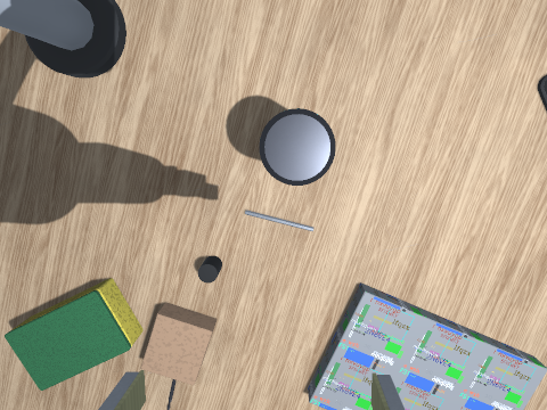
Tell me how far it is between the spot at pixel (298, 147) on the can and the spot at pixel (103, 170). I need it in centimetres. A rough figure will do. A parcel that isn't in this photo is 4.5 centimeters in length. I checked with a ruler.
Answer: 24
